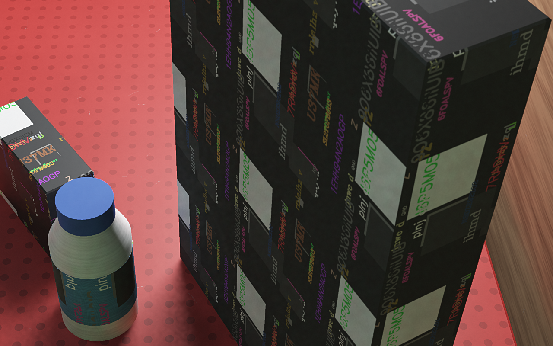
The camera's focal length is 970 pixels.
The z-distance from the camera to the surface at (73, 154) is 56 centimeters.
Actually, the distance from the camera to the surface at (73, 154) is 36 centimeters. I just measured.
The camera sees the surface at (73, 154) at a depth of 36 centimeters.
